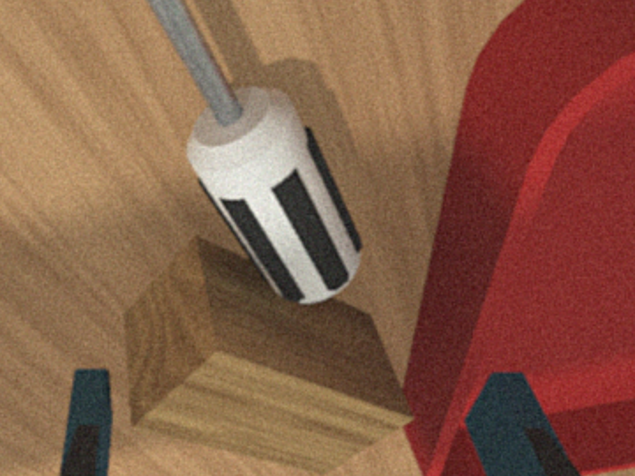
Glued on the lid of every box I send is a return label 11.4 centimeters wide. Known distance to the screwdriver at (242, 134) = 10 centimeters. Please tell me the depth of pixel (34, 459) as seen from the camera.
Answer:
18 centimeters
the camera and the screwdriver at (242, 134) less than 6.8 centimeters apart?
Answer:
no
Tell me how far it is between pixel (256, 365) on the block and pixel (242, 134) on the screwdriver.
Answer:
4.5 centimeters
